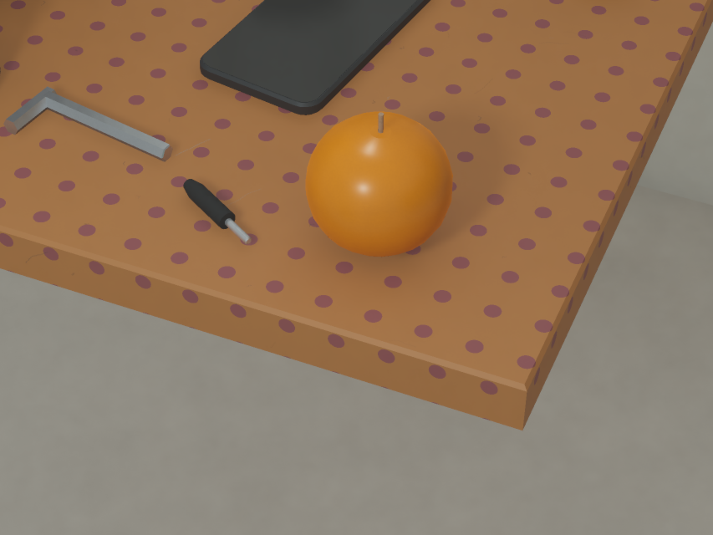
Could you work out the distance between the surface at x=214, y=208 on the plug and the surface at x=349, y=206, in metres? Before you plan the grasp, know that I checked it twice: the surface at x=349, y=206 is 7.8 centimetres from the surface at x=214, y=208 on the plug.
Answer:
0.078 metres
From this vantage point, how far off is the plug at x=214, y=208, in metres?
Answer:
0.838 metres
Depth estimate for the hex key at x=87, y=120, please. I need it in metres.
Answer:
0.887 metres
